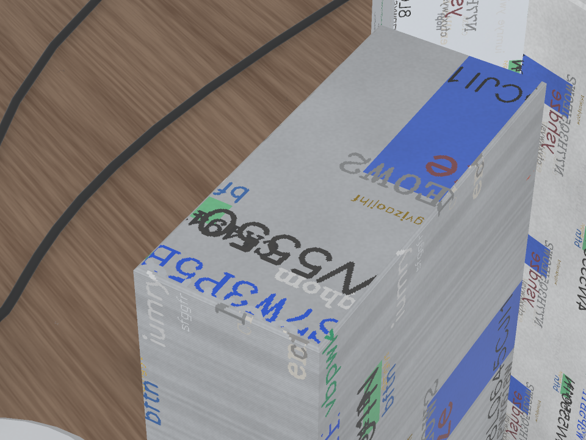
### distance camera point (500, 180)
about 35.2 cm

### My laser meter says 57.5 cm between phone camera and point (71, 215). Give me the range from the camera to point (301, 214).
about 32.4 cm

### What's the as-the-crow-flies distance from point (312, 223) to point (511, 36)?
about 21.9 cm

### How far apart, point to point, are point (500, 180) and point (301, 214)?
about 5 cm

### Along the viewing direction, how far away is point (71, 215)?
57.5 cm

